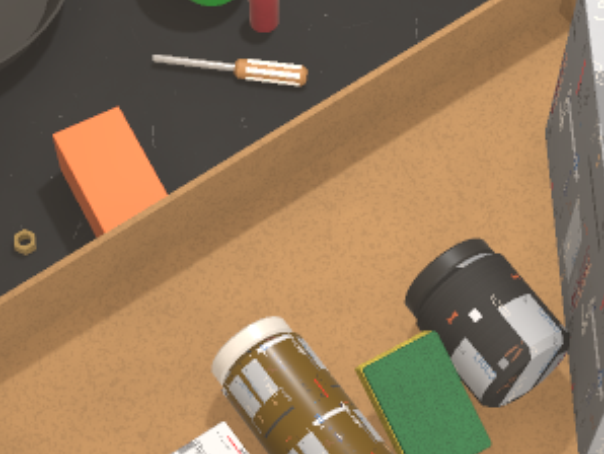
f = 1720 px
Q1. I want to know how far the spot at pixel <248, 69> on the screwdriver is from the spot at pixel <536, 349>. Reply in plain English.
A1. I'd say 35.2 centimetres.

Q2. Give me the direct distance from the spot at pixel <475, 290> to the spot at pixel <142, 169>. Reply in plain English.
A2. approx 27.1 centimetres

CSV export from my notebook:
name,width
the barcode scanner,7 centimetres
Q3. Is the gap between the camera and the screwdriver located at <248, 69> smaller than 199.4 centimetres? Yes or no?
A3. yes

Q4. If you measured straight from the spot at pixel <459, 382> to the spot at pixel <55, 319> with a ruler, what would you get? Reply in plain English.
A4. That's roughly 30.9 centimetres.

